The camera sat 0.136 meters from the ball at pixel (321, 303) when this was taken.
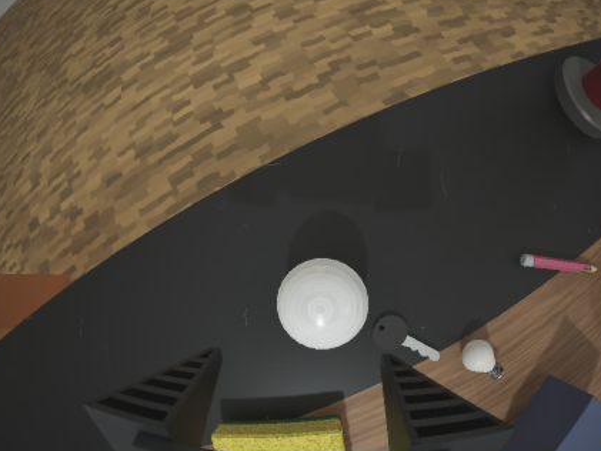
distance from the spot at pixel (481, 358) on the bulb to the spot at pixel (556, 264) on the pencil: 0.086 meters
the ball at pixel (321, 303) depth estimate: 0.136 meters
